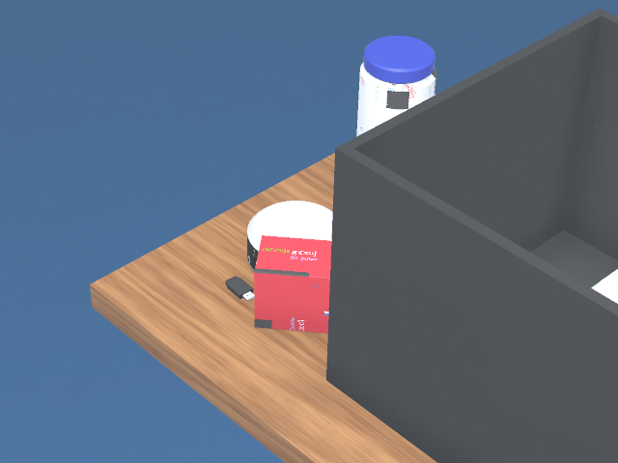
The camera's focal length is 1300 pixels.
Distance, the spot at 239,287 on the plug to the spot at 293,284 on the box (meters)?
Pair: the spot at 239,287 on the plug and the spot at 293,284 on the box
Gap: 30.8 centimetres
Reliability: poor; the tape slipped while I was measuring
0.079 meters
